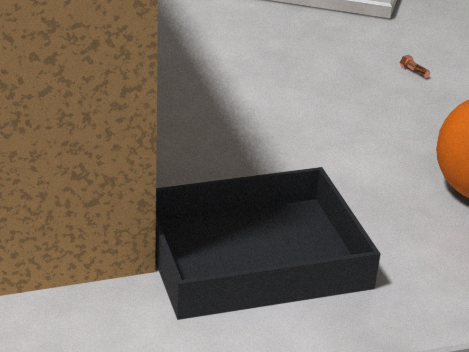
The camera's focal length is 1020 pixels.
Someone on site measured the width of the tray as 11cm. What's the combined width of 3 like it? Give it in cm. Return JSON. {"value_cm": 33}
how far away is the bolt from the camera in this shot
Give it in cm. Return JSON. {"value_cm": 73}
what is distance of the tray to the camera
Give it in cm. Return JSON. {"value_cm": 56}
